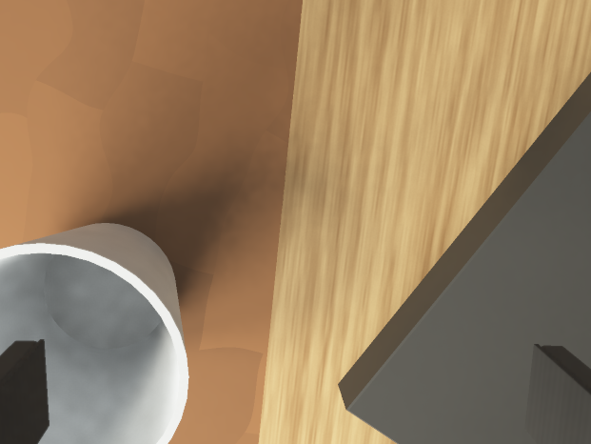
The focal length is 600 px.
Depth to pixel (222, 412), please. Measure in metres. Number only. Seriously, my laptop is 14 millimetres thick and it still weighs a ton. 0.291
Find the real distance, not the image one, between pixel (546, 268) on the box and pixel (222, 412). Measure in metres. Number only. 0.163
